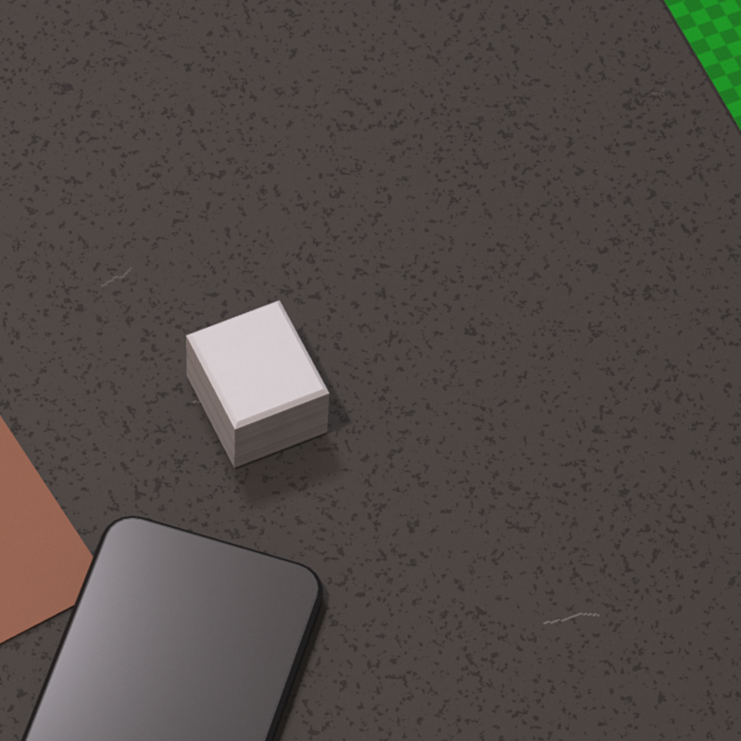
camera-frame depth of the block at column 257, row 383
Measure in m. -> 1.26 m
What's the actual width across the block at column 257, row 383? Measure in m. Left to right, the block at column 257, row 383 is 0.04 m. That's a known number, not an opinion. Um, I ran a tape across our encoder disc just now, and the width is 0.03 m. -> 0.04 m
